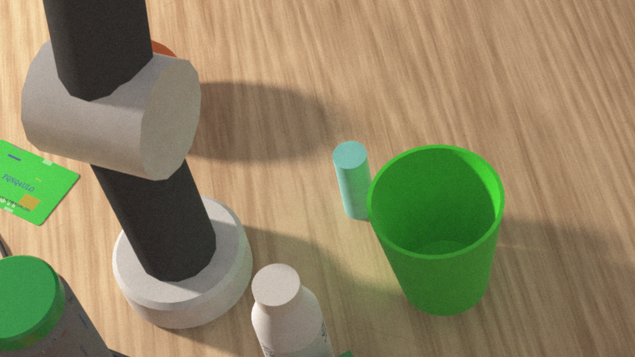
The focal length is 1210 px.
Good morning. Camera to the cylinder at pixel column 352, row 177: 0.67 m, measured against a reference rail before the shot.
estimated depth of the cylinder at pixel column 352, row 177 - 0.67 m
